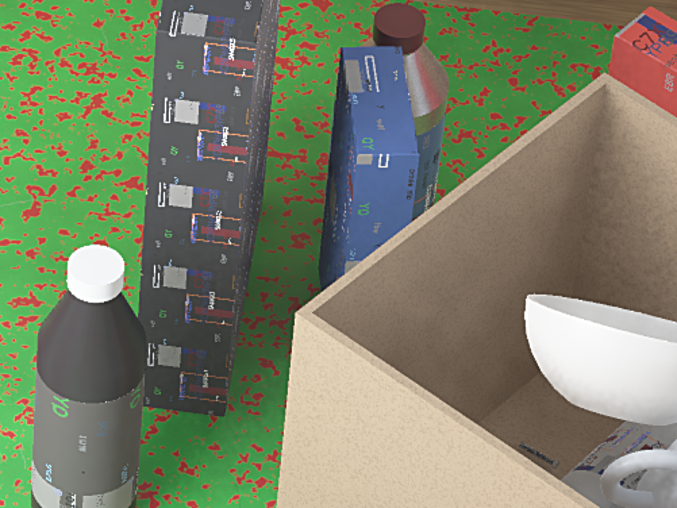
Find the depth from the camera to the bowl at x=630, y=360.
about 2.4 meters

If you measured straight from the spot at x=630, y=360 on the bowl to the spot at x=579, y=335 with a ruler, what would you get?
about 0.03 meters

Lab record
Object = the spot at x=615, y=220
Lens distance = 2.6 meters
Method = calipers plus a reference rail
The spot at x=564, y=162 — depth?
about 2.55 meters

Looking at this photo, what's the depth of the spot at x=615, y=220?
2.6 meters

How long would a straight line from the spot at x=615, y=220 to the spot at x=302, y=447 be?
about 0.25 meters

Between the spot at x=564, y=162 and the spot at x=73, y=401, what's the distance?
about 0.3 meters

